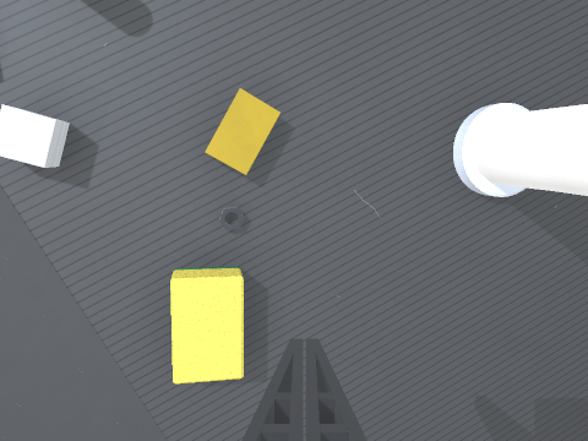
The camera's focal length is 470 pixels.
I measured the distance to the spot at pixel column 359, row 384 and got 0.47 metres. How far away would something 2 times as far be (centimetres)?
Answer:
94 cm
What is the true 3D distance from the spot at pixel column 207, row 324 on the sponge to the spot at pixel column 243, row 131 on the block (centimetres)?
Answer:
16.4 cm
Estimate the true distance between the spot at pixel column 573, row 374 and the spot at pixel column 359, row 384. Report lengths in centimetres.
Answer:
25.3 cm
